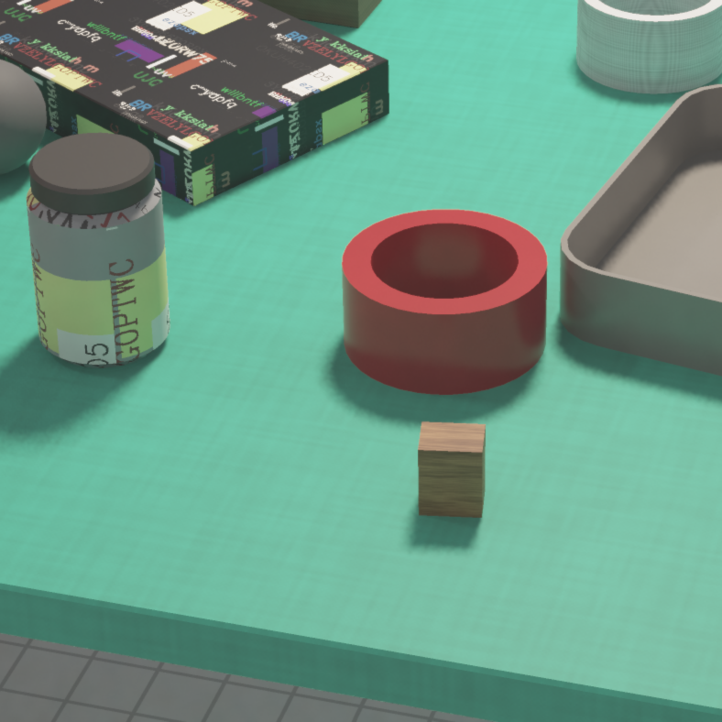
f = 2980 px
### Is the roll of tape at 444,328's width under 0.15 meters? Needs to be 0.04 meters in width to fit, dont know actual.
Yes.

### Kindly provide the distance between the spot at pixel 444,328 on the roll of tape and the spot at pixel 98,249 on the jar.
Approximately 0.18 meters.

